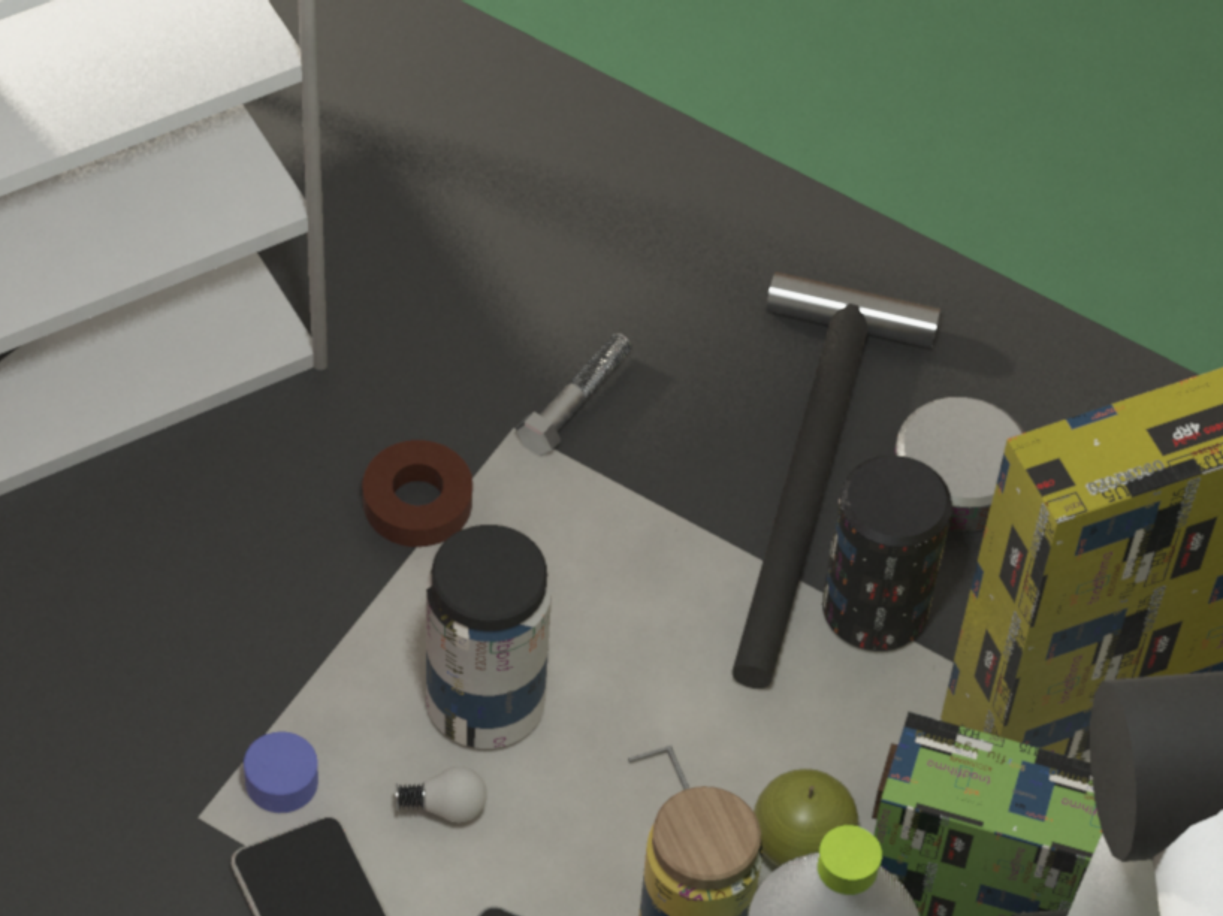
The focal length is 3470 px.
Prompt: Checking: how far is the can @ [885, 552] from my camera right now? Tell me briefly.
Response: I'd estimate 2.03 m.

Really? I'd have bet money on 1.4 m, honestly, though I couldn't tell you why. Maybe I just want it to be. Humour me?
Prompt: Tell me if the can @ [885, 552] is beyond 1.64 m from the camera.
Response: yes

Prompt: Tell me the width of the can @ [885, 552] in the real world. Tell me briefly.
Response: I'd estimate 0.07 m.

